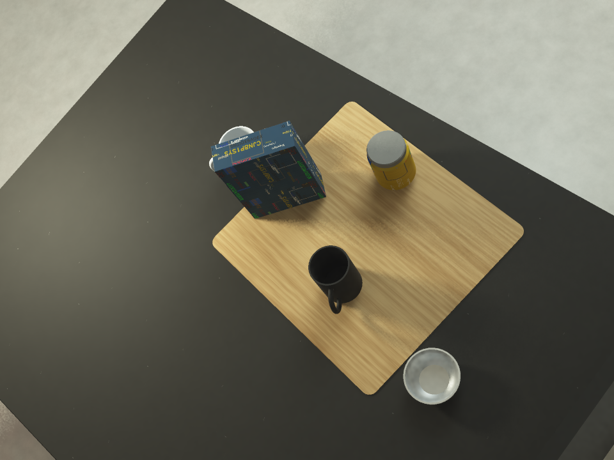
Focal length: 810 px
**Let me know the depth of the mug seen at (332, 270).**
Approximately 1.6 m

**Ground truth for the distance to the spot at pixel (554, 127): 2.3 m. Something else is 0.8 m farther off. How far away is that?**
3.1 m

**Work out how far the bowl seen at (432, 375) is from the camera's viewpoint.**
Approximately 1.48 m

